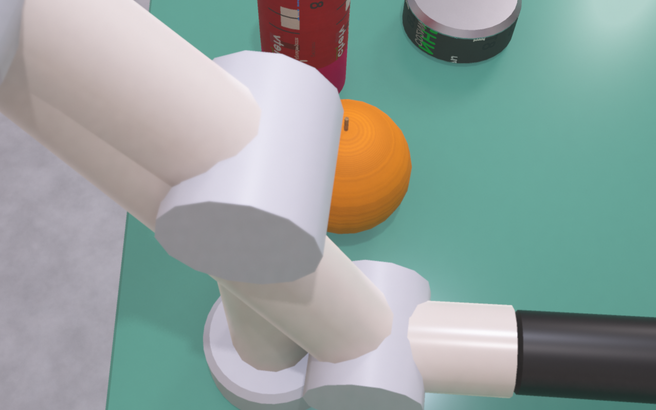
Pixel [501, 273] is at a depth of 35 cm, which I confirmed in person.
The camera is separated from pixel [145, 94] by 17 cm.
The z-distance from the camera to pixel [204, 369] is 32 cm.
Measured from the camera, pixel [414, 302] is 27 cm away.
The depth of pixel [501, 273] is 35 cm.
